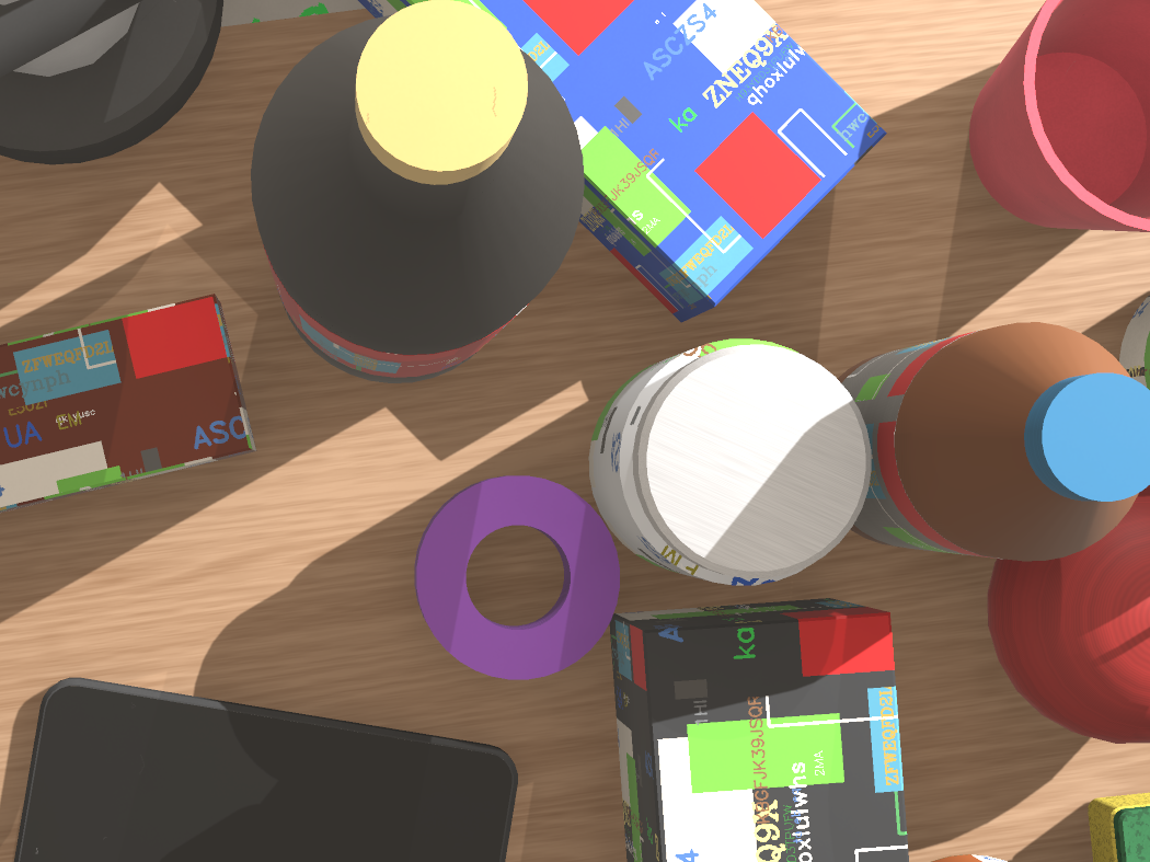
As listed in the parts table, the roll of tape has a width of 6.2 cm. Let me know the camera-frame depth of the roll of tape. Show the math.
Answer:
Actual size ~ 6.2 cm (given)
Edges: (414, 577), (619, 577)
Apparent size = 619 - 414 = 205 px
Focal length ~ 2150 px
Depth = focal length * actual size / apparent size = 2150 * 6.2 / 205 = 65.0 cm
